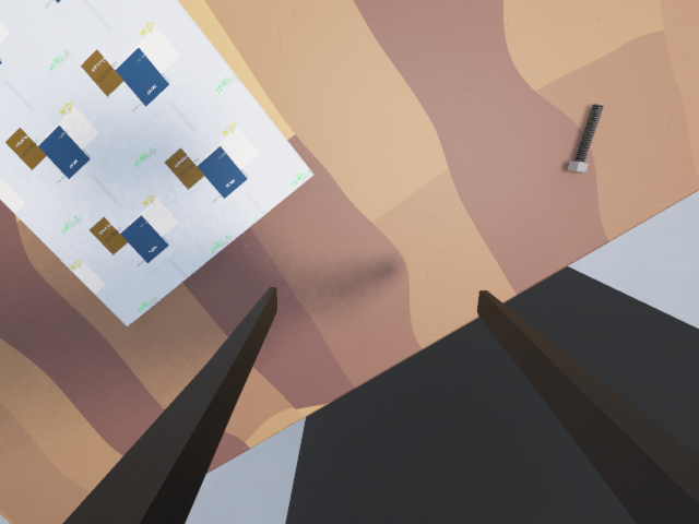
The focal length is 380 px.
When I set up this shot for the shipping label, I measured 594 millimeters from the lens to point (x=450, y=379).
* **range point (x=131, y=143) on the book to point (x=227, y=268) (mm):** 81
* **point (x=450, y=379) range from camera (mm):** 594
